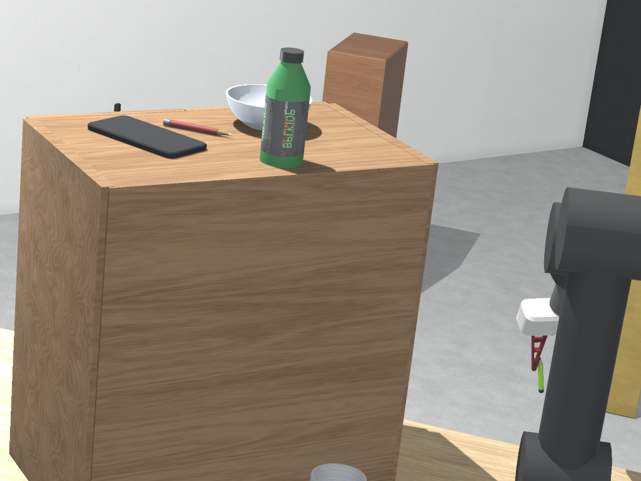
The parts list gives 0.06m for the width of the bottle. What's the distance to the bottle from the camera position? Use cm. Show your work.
Physical size ≈ 6.0 cm (as stated)
Endpoints: (264, 105), (308, 109)
Size in the image = √((308 - 264)² + (109 - 105)²) = 44 px
Focal length ≈ 1620 px
Distance from the camera = focal length × physical size / size in the image = 1620 × 6.0 / 44 = 220.9 cm
